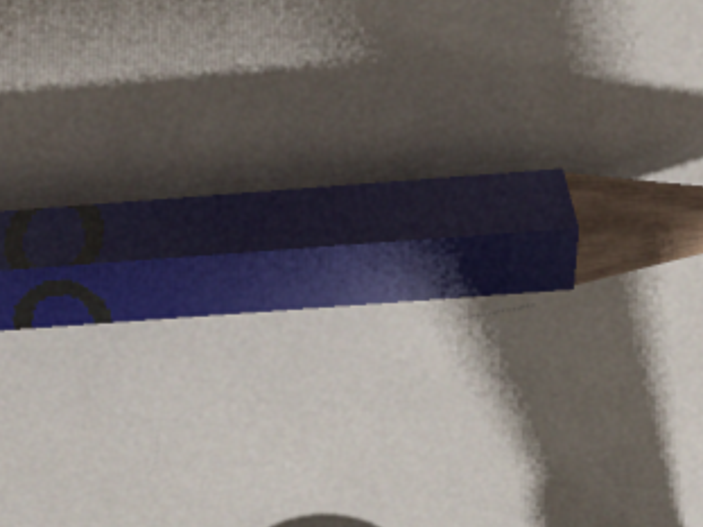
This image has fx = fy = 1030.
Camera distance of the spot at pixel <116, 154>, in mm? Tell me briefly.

Estimated at 80 millimetres.

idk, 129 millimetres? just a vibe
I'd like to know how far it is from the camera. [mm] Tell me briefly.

Roughly 80 millimetres.

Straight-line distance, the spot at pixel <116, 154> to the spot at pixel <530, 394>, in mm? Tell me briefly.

43 millimetres

